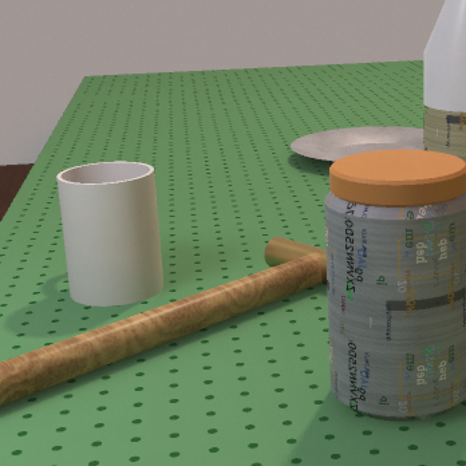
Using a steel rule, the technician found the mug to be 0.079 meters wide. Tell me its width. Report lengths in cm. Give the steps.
Physical size ~ 7.9 cm (your figure)
There's nothing to calculate: the width is 7.9 cm.
